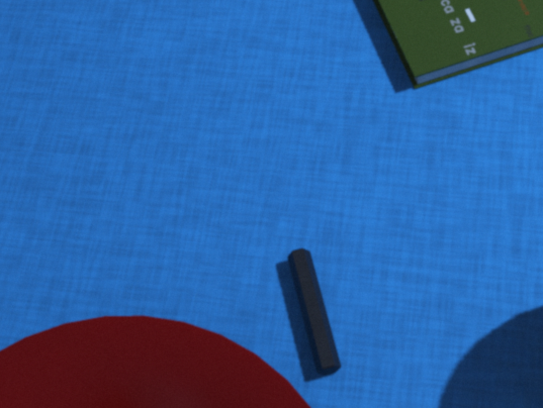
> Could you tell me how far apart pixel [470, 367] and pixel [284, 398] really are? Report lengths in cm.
about 7 cm
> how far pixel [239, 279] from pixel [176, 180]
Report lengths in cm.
about 5.4 cm
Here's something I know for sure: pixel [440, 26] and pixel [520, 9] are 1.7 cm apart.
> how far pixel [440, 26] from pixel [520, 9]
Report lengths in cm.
1.7 cm
